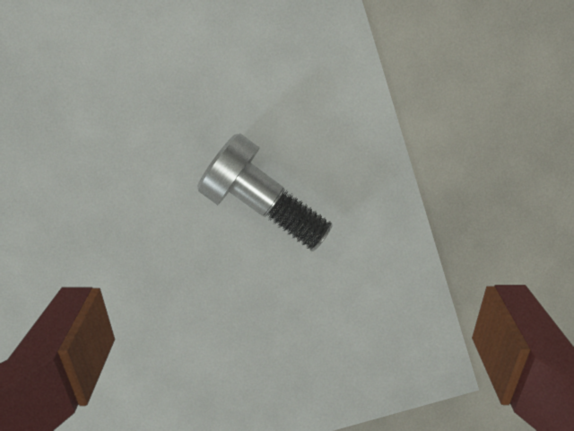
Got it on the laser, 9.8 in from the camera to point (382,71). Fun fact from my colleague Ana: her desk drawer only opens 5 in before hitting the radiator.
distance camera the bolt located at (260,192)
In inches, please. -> 9.3 in
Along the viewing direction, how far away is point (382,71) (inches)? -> 9.8 in
